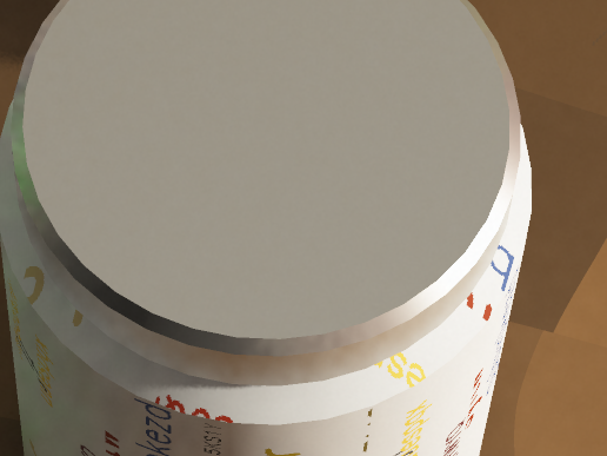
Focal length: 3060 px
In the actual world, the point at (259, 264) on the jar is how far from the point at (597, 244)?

approximately 15.5 cm

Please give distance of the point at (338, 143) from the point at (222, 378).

approximately 4.2 cm

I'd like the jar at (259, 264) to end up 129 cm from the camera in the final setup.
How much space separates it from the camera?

approximately 47.9 cm

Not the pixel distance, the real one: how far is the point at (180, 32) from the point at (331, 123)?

approximately 3 cm

